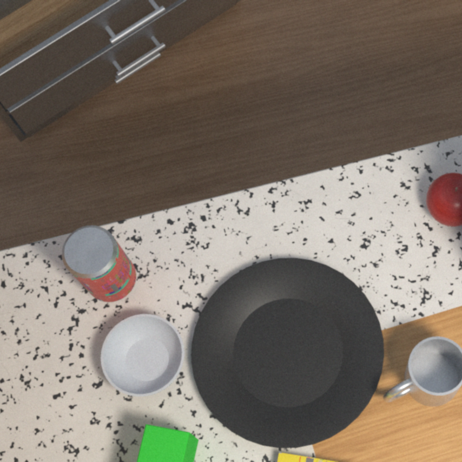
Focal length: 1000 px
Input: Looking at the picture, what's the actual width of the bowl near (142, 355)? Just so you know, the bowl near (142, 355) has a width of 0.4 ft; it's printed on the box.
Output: The answer is 0.4 ft.
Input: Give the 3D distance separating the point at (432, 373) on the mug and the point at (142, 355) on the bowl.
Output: 1.5 ft
